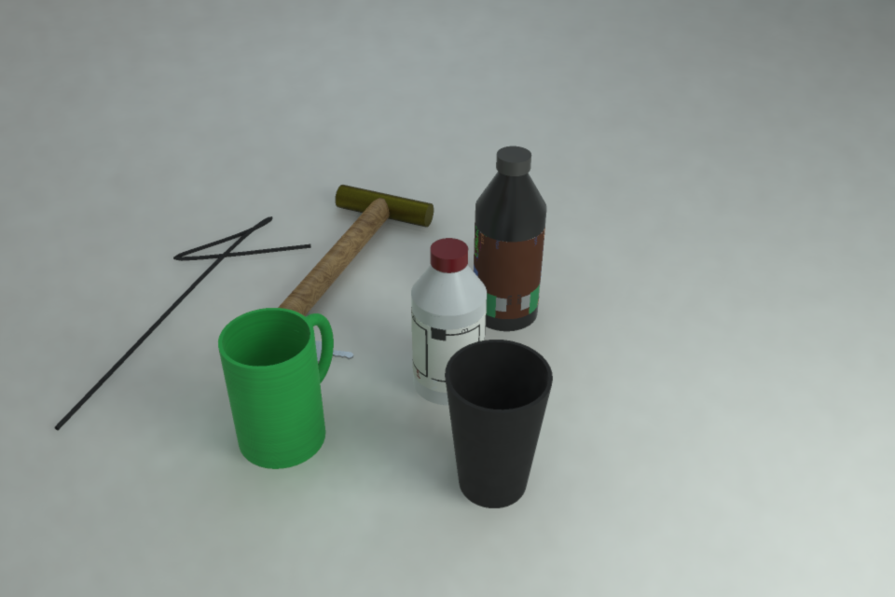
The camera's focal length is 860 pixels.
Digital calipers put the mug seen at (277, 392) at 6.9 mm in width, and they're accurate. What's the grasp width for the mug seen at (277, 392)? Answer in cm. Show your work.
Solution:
6.9 mm can't be right, so I'll go by the picture.
Depth: about 65.1 cm
Endpoints: (227, 388), (320, 388)
Apparent span = 320 - 227 = 93 px
Actual span = depth * apparent span / focal length = 65.1 * 93 / 860 = 7.0 cm
